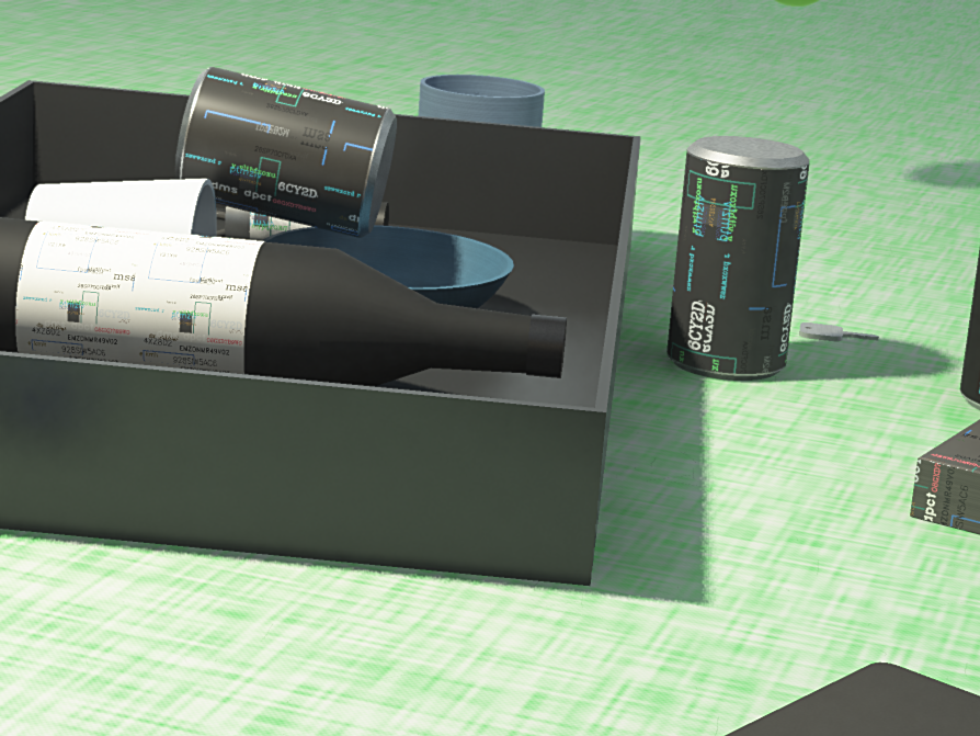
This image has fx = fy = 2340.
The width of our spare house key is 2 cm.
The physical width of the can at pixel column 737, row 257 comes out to 7 cm.
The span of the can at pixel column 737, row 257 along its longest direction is 13 cm.
